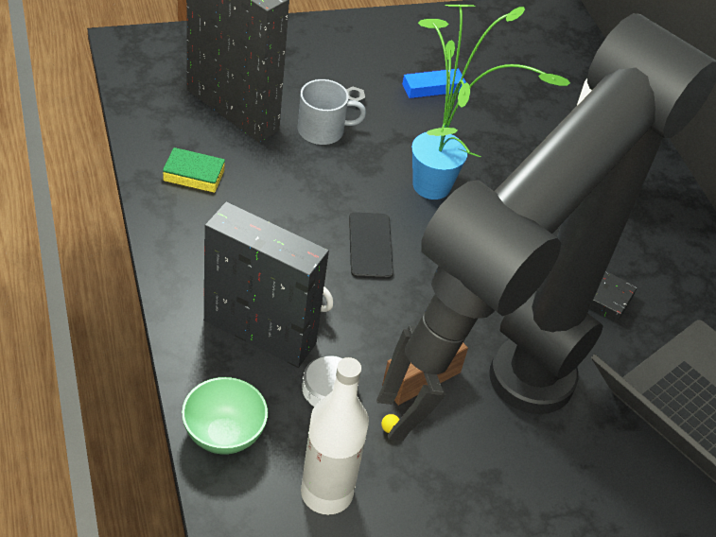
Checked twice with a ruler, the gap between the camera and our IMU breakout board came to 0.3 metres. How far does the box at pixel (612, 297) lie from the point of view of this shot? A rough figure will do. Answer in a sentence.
The box at pixel (612, 297) is at a depth of 1.9 metres.
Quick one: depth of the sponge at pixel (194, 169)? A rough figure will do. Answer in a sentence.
Measured from the camera, the sponge at pixel (194, 169) is 2 metres away.
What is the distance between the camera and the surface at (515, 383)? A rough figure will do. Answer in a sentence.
Measured from the camera, the surface at (515, 383) is 1.7 metres away.
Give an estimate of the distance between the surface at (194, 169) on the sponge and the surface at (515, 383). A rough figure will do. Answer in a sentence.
The distance from the surface at (194, 169) on the sponge to the surface at (515, 383) is 0.7 metres.
